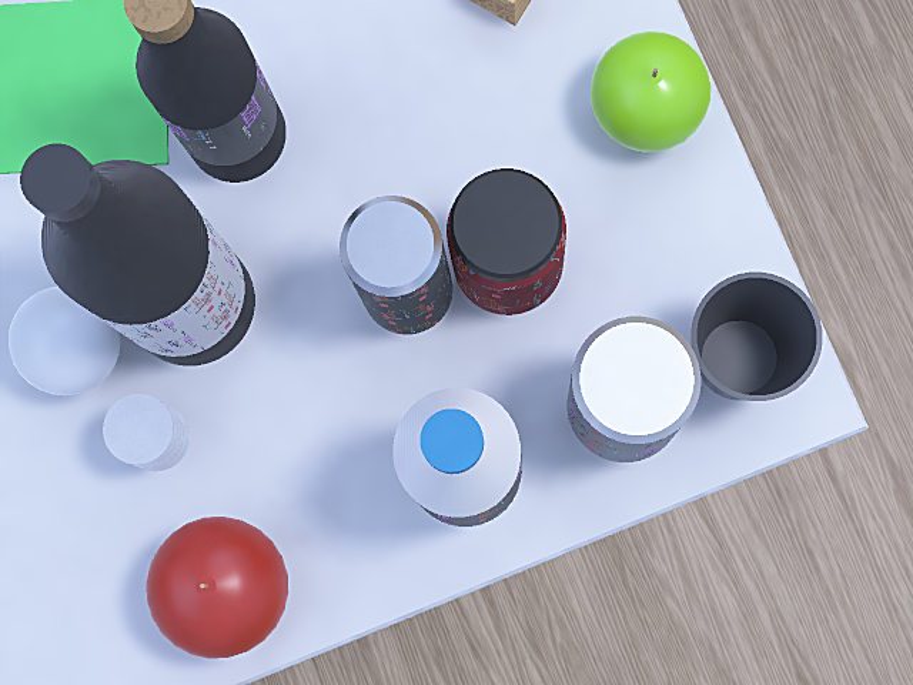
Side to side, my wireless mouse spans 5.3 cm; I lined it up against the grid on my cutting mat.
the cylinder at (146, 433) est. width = 3.7 cm
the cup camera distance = 101.6 cm
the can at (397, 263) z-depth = 89.9 cm
